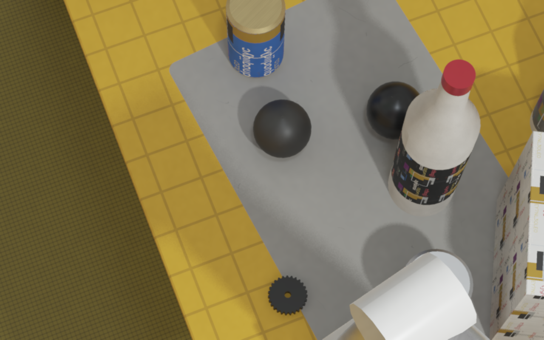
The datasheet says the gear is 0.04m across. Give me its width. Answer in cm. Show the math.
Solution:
True size ≈ 4.0 cm (as stated)
There's nothing to calculate: the width is 4.0 cm.
